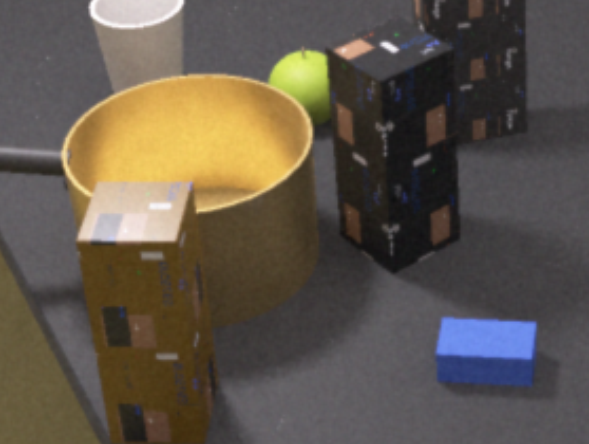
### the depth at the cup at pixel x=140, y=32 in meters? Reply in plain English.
It's roughly 1.72 meters from the lens.

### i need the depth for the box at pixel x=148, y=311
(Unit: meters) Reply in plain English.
The box at pixel x=148, y=311 sits about 1.37 meters away.

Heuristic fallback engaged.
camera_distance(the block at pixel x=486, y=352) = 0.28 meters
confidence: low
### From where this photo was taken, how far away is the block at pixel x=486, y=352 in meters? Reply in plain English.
I'd estimate 1.45 meters.

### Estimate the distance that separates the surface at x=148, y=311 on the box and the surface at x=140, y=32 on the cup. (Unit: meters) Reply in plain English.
Close to 0.42 meters.

